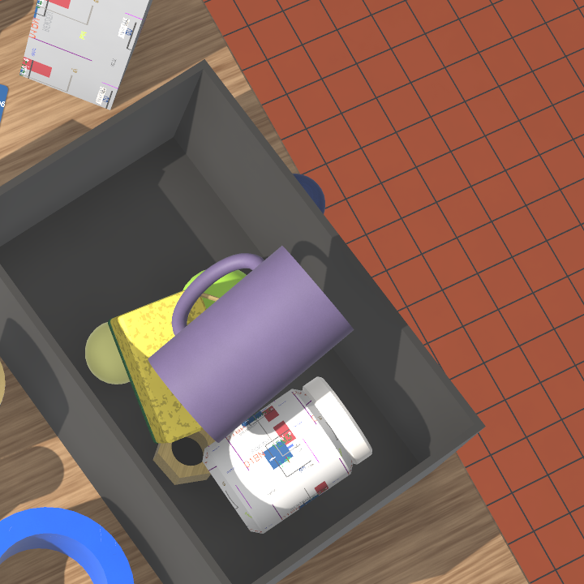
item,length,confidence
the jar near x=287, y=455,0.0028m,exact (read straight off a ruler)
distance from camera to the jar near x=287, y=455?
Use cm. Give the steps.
0.0028m can't be right, so I'll go by the picture.
Actual size ≈ 9.4 cm
Opposite edges: (226, 496), (348, 413)
Size in the image = sqrt((348 - 226)^2 + (496 - 413)^2) = 148 px
Focal length ≈ 2150 px
Depth = focal length * actual size / size in the image = 2150 * 9.4 / 148 = 136.6 cm
